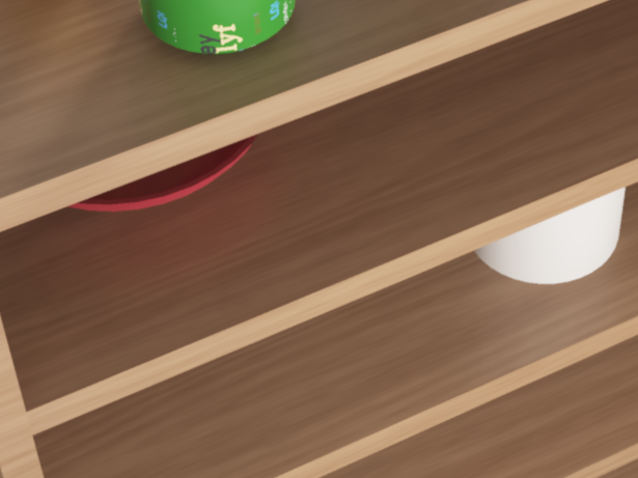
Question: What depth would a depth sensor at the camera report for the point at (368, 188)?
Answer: 87.5 cm

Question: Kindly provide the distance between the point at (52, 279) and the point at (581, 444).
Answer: 39.5 cm

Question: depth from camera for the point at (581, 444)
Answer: 109.1 cm

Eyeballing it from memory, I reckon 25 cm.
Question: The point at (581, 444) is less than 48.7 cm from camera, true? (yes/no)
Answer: no

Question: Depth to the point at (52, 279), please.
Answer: 84.2 cm

